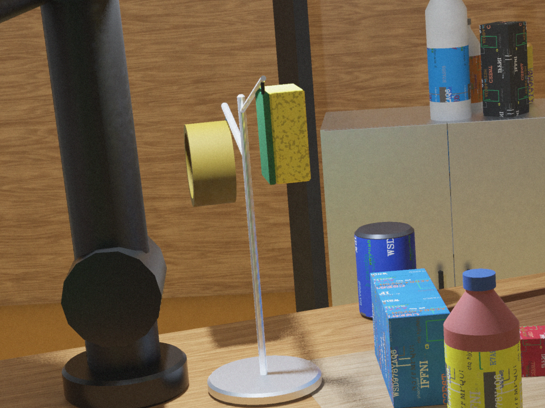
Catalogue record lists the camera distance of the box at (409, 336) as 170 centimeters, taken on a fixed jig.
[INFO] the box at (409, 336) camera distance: 170 centimeters
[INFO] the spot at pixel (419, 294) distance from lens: 178.8 centimeters
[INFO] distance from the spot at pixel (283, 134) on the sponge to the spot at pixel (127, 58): 392.1 centimeters
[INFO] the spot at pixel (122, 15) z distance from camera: 535.3 centimeters
